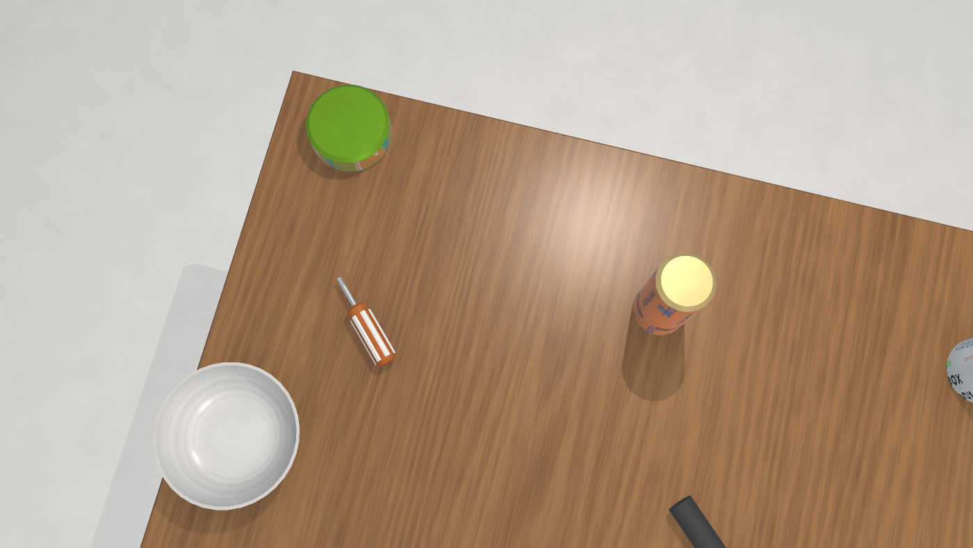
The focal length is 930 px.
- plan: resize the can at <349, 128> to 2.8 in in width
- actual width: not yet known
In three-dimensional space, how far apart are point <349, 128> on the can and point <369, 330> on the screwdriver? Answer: Looks like 8.1 in.
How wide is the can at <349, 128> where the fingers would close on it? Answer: 3.3 in or so.
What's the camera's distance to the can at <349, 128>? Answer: Around 37.2 in.
